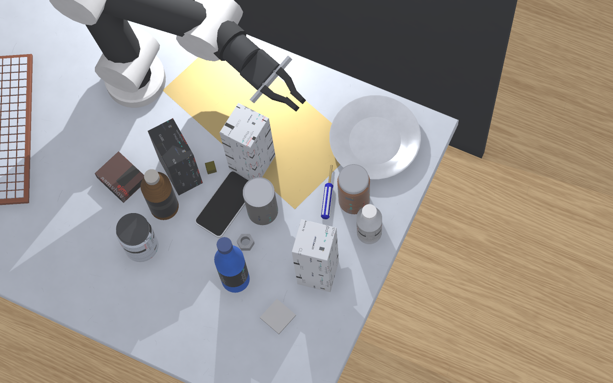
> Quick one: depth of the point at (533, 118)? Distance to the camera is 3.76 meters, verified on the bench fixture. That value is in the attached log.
3.76 meters
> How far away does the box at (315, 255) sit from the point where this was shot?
2.52 meters
